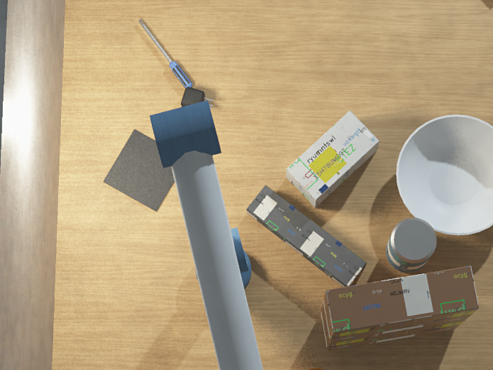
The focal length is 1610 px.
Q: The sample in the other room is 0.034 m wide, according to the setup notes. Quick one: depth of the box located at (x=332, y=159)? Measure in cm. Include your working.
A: Physical span ≈ 7.2 cm
Edge pixels: (316, 141), (348, 176)
Apparent span = sqrt((348 - 316)^2 + (176 - 141)^2) = 47 px
Distance from the camera = focal length * physical span / apparent span = 1610 * 7.2 / 47 = 246.6 cm
